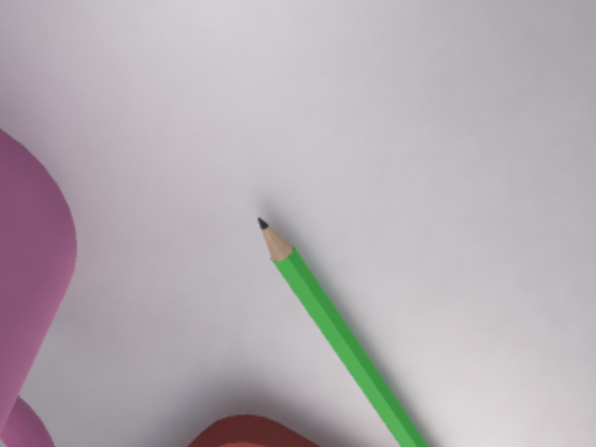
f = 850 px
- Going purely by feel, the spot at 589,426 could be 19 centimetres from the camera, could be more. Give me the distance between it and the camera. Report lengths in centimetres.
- 25.5 centimetres
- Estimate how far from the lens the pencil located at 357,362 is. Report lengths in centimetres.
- 23.5 centimetres
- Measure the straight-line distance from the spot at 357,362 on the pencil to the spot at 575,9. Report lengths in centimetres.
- 11 centimetres
